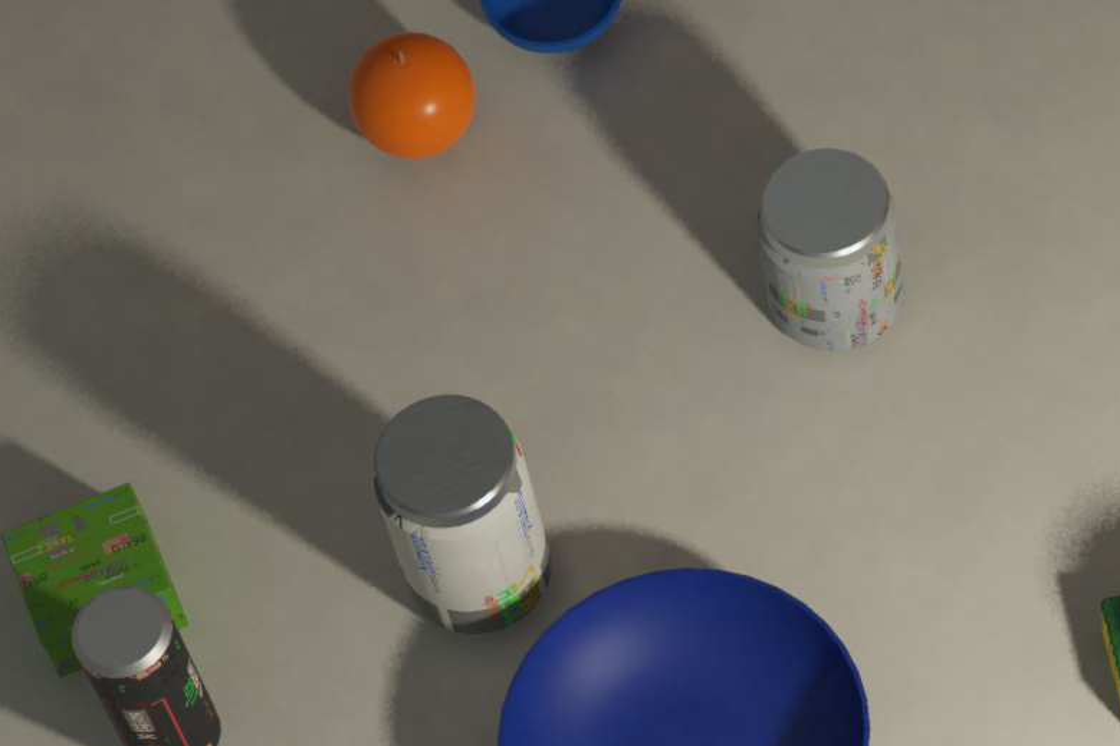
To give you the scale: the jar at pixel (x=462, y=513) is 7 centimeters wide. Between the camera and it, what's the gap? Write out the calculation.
True span = 7.0 cm (as stated)
Edges: (391, 537), (532, 491)
Span in the image = sqrt((532 - 391)^2 + (537 - 491)^2) = 148 px
Focal length ≈ 3940 px
Distance from the camera = focal length * true span / span in the image = 3940 * 7.0 / 148 = 186.4 cm
